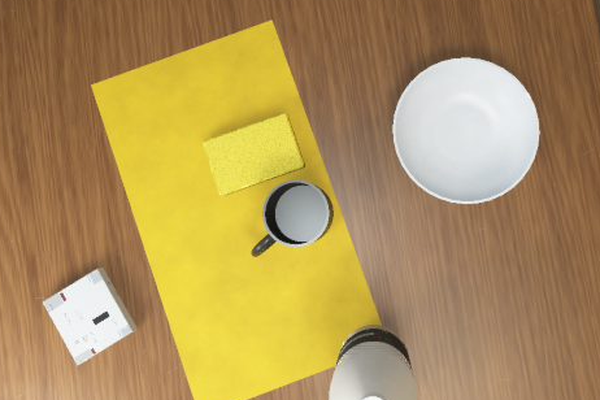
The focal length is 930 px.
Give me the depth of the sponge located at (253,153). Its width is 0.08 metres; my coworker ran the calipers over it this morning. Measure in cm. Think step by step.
Actual size = 8.0 cm (from the question)
Edges: (244, 127), (262, 180)
Apparent size = √((262 − 244)² + (180 − 127)²) = 56 px
Depth = focal length × actual size ÷ apparent size = 930 × 8.0 ÷ 56 = 132.9 cm
